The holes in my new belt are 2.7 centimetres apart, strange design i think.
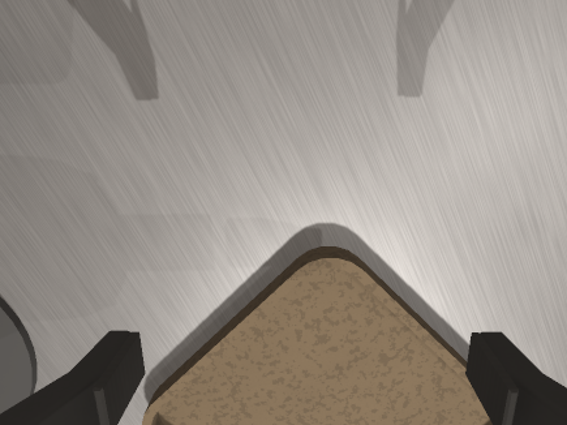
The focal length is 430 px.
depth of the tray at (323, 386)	19.4 centimetres
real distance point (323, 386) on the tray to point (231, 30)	15.4 centimetres
